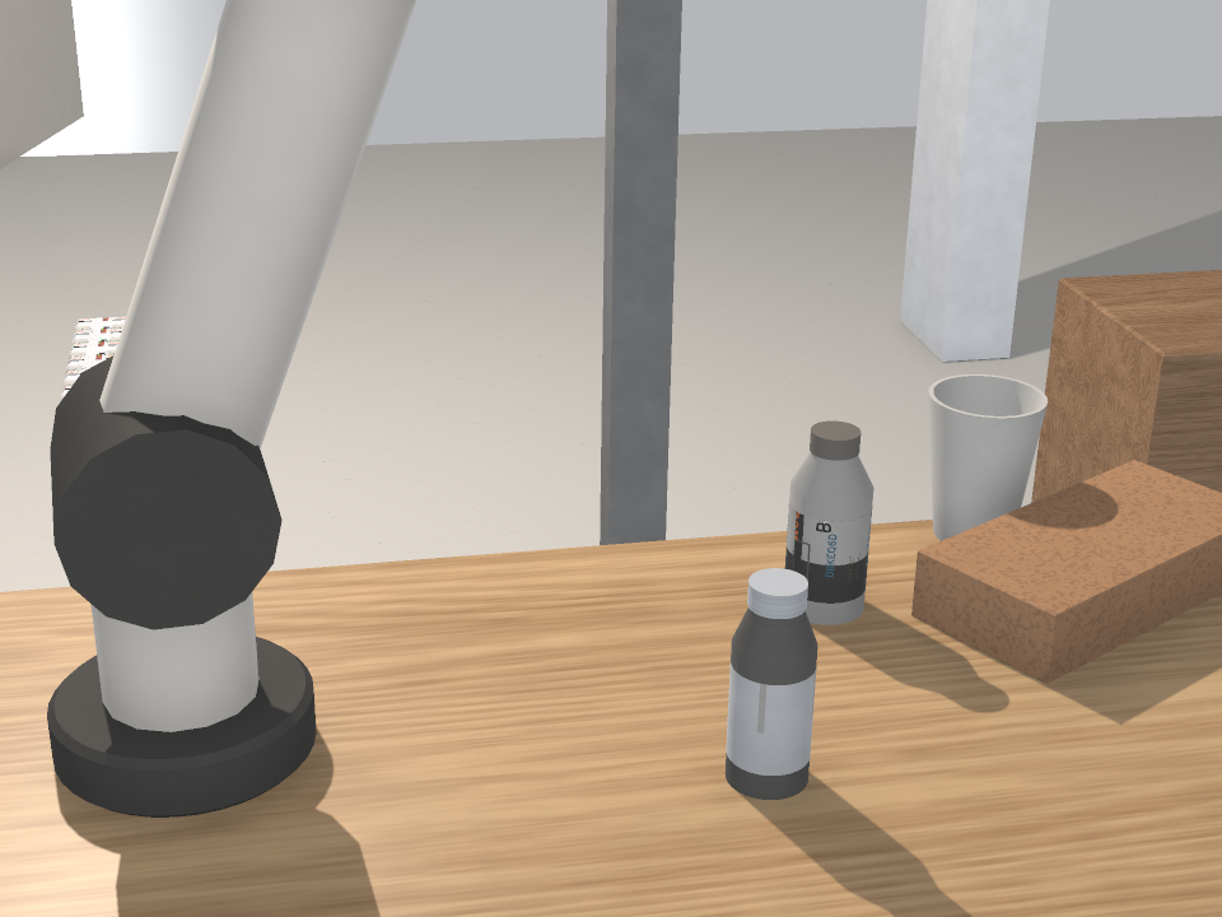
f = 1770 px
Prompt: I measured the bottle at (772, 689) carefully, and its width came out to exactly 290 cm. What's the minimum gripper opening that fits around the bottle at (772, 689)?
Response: It looks closer to 4.2 cm, so I'd double-check that 290 cm.

